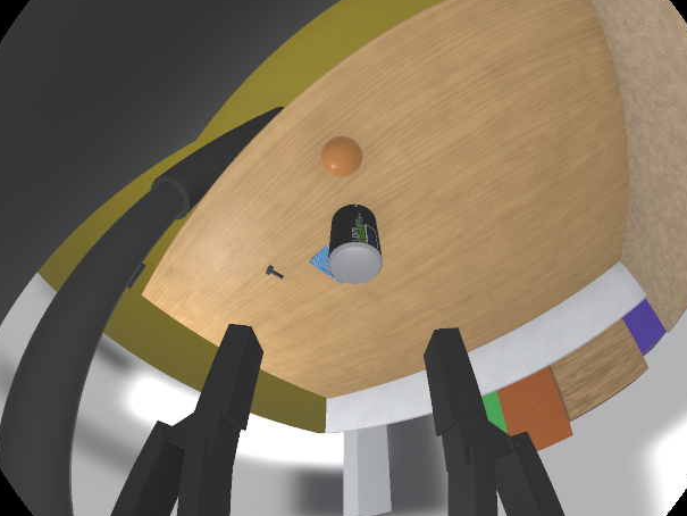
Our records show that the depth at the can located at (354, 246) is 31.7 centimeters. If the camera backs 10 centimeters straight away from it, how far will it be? 41.7 centimeters
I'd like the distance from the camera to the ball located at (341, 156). roughly 29.6 centimeters
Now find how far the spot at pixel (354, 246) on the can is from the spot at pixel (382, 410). roughly 73.9 centimeters
